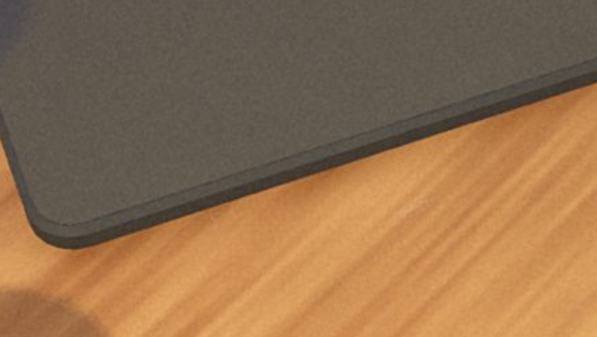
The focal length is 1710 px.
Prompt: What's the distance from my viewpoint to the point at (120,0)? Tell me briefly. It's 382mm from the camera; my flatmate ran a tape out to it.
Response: That's 382mm.

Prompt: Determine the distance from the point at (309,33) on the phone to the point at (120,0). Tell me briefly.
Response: It comes to 43mm.

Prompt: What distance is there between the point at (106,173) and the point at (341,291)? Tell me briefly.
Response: 55mm

